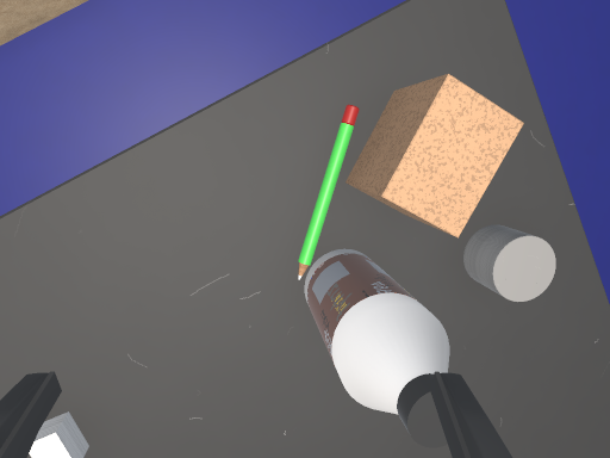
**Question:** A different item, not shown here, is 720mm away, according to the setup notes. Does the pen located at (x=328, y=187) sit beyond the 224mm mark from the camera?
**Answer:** Yes

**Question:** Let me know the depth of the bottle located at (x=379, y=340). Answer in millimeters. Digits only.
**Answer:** 226

